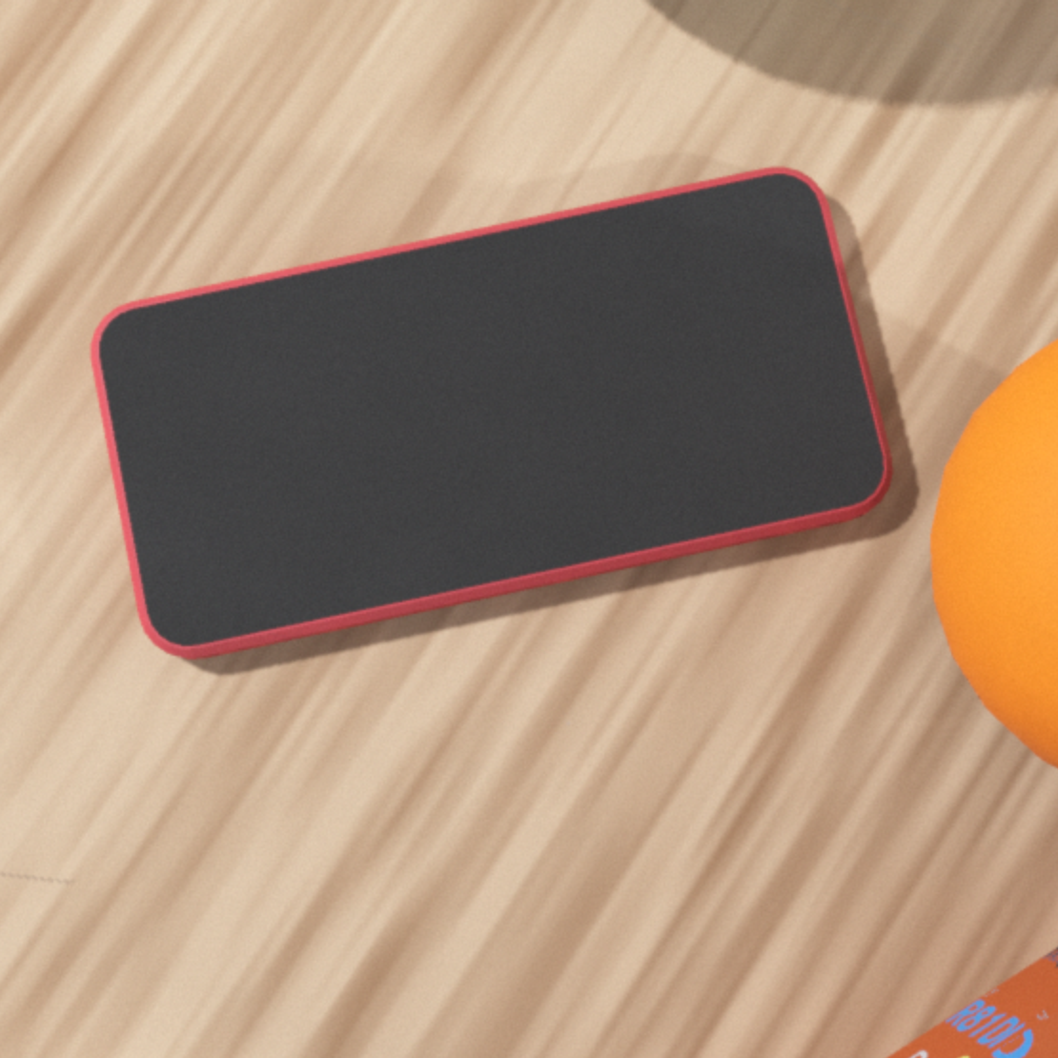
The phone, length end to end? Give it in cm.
14.2 cm

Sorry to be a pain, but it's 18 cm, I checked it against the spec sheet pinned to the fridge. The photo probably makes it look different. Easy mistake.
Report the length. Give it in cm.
18 cm

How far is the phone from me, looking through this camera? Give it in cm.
36.3 cm

